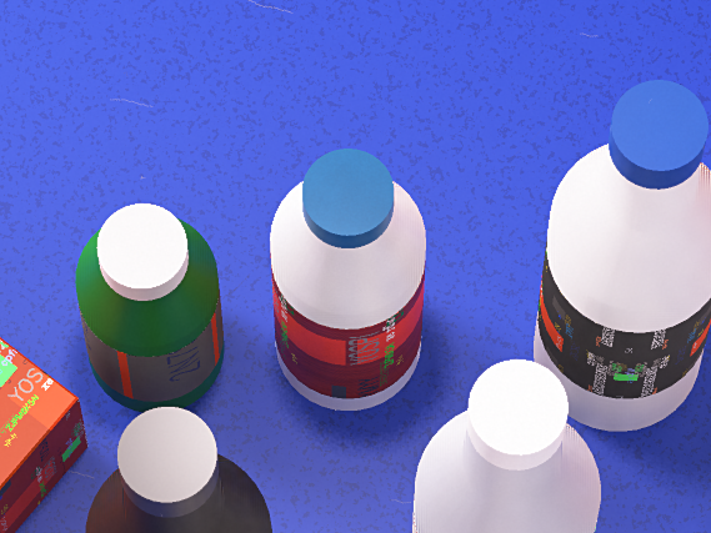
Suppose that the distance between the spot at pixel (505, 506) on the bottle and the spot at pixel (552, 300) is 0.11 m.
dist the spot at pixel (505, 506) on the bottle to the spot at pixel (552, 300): 0.11 m
